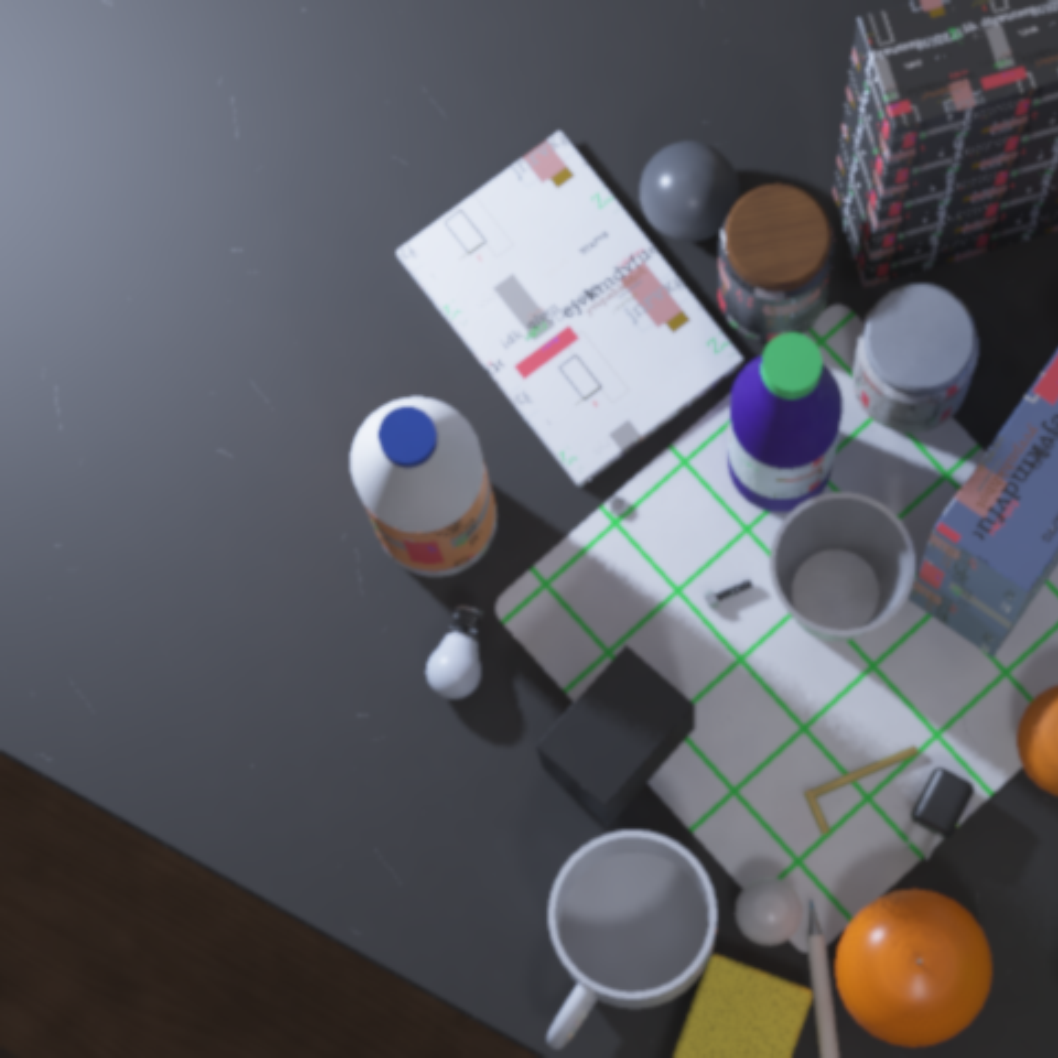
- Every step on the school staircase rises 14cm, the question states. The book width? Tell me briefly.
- Maybe 12cm.
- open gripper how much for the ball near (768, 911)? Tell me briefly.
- Just about 3cm.
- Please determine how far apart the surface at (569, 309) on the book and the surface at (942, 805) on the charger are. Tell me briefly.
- I'd say 35cm.
